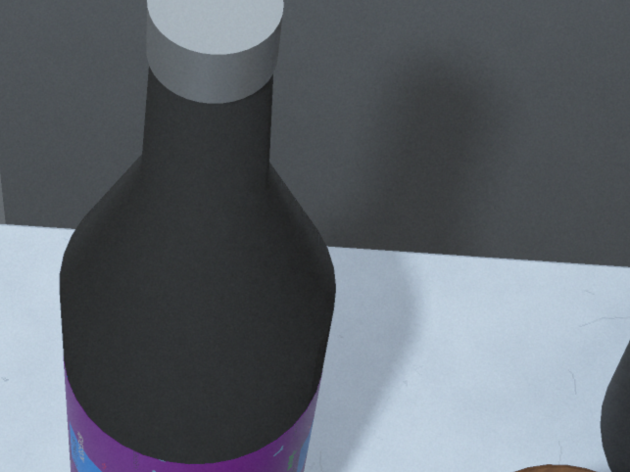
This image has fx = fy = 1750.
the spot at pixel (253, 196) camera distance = 42.7 cm.
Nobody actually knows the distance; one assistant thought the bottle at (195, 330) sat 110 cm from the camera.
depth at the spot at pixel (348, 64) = 102.8 cm.
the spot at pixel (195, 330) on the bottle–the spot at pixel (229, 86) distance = 8.3 cm.
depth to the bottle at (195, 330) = 44.5 cm.
